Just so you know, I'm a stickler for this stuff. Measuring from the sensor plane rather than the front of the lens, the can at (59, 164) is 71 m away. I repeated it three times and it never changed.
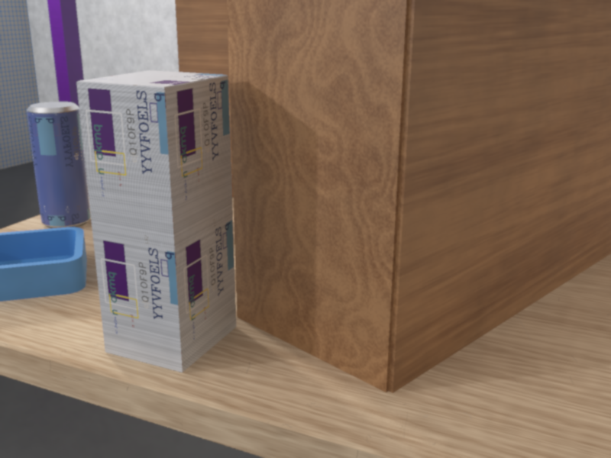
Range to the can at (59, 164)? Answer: About 71 centimetres, going by the photo. Is 71 m a typo?
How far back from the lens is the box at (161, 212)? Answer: 42 centimetres
